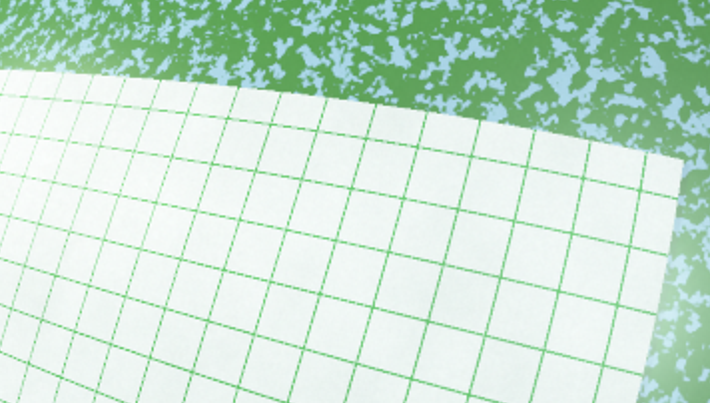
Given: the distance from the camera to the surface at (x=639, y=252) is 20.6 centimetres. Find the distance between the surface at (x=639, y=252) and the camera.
20.6 centimetres
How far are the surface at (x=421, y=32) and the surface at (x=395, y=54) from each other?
1.3 centimetres
